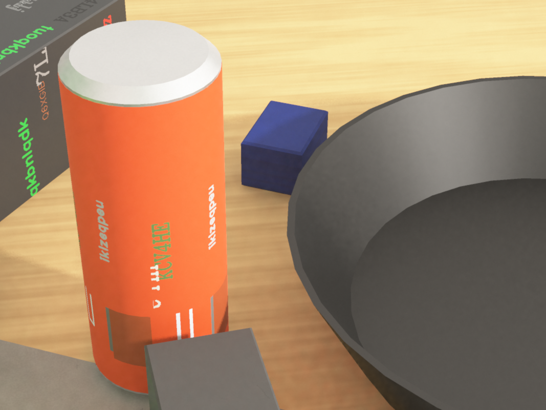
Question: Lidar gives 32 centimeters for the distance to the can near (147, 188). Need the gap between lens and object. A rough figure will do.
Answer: It's 32 centimeters away.

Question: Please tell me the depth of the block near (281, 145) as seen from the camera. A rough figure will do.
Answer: That's 46 centimeters.

